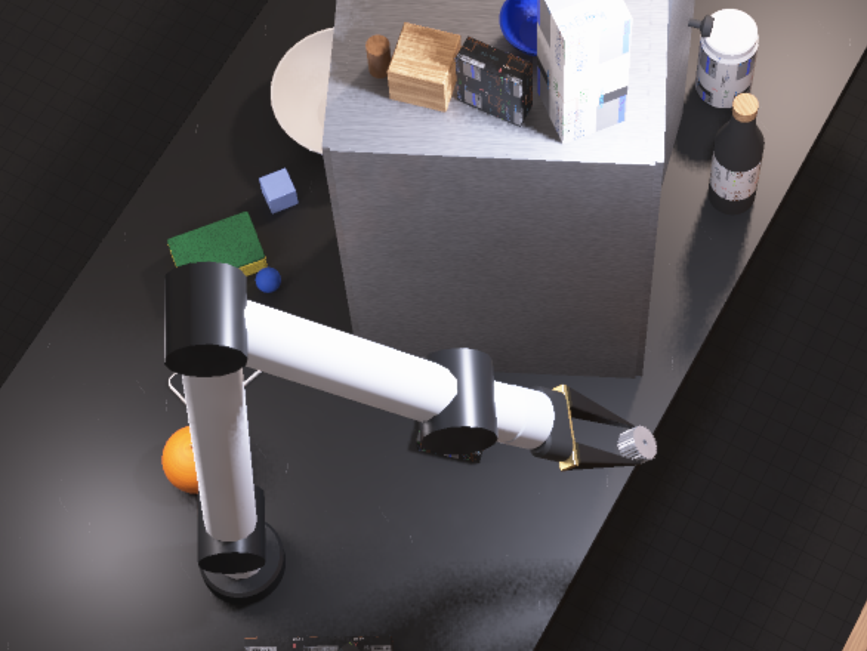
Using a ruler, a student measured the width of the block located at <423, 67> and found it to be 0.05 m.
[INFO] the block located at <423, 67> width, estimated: 0.05 m
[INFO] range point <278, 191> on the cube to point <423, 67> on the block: 0.48 m
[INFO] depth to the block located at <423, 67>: 1.82 m
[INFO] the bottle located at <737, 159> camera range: 2.18 m
